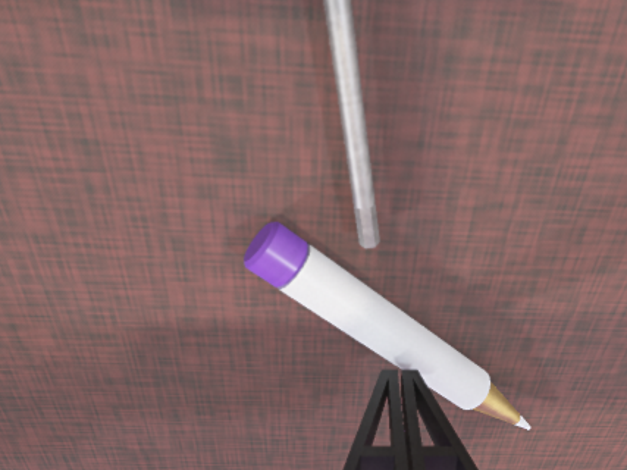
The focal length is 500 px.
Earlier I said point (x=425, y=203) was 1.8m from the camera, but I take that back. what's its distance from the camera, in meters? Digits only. 0.11
